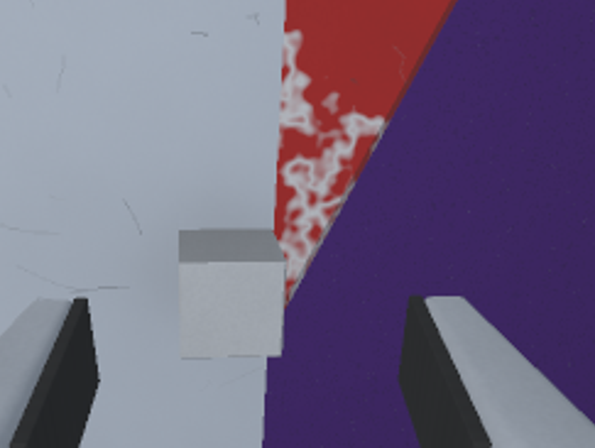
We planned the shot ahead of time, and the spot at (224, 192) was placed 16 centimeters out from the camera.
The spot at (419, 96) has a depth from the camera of 130.2 centimeters.
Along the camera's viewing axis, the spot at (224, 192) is 16 centimeters out.
